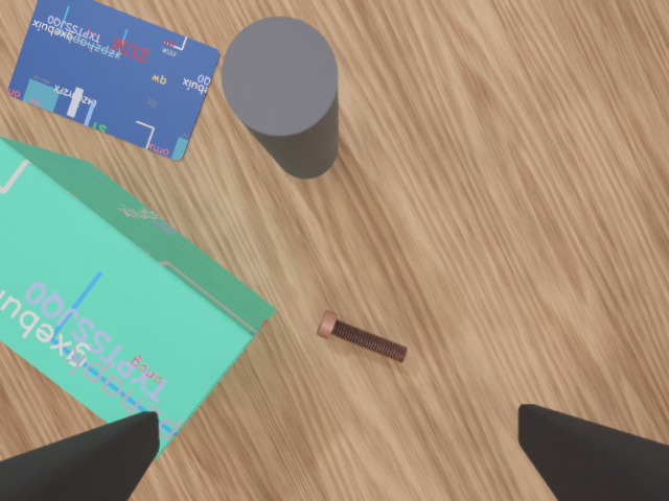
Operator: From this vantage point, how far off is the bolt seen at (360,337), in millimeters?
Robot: 159 millimetres
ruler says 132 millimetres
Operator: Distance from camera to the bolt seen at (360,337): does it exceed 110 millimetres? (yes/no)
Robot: yes
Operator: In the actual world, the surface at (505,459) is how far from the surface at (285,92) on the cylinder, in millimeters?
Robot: 155 millimetres
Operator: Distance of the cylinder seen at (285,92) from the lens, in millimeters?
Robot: 76 millimetres
